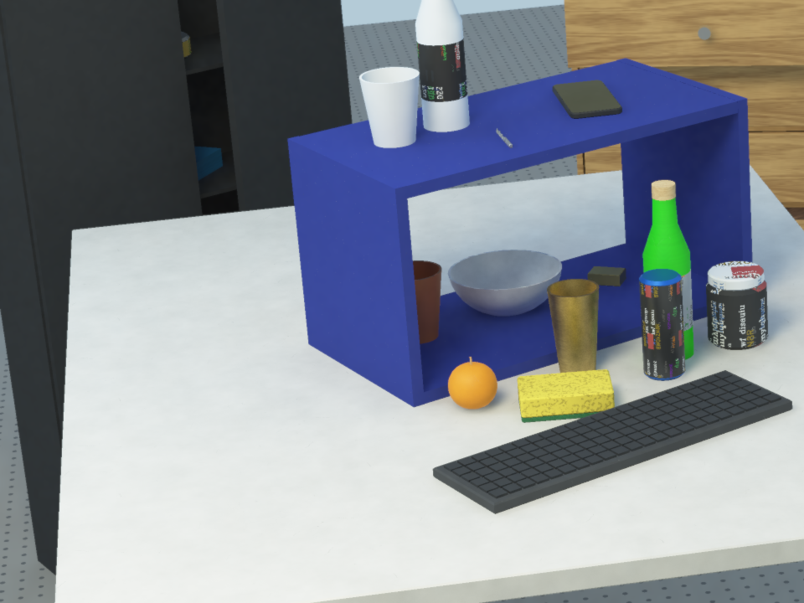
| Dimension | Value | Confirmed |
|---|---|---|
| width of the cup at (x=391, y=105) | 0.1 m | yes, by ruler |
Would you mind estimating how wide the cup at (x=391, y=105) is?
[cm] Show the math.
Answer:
True size = 10.0 cm (from the question)
So the width is 10.0 cm.
